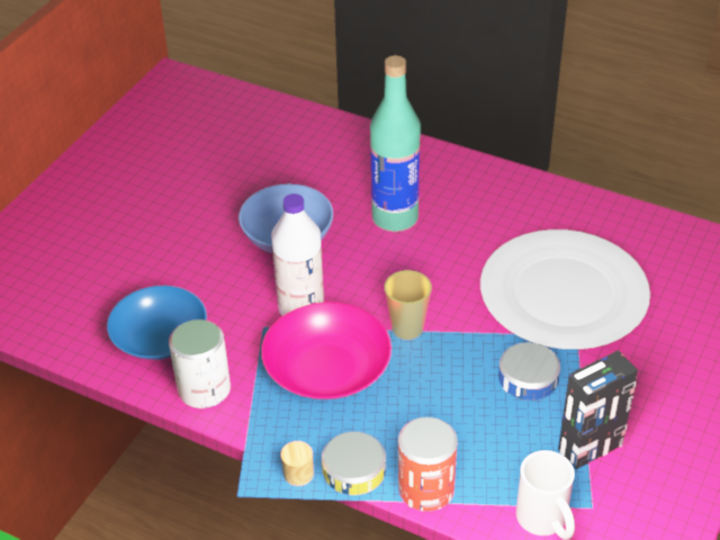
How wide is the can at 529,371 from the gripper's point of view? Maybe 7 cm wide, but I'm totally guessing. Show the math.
Distance from the camera ≈ 177.3 cm
Edge pixels: (498, 371), (559, 371)
Size in the image = 559 − 498 = 61 px
Focal length ≈ 1270 px
Real size = distance from the camera × size in the image / focal length = 177.3 × 61 / 1270 = 8.5 cm
